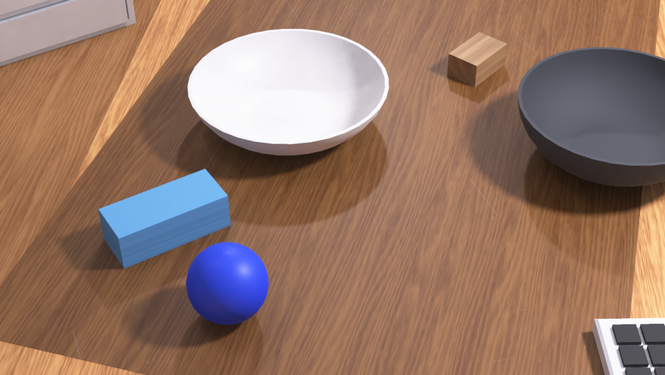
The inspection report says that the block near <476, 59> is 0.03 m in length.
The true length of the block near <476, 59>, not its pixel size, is 0.03 m.
